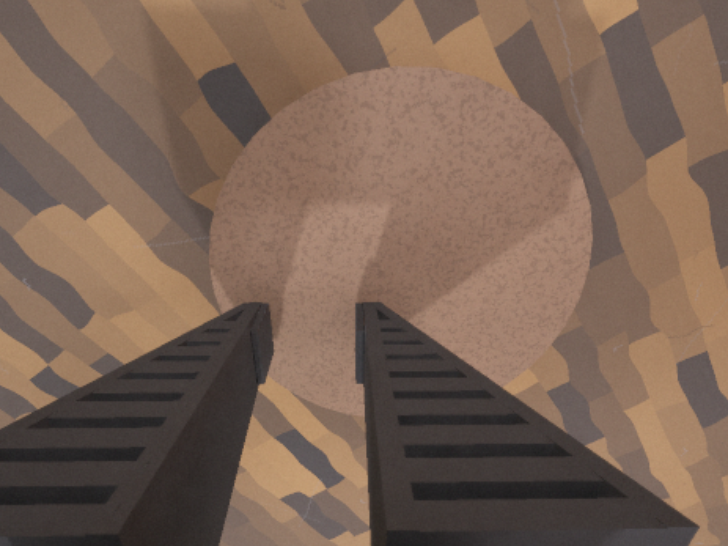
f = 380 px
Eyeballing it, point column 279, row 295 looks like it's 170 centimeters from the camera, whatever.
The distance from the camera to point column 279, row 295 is 10.6 centimeters.
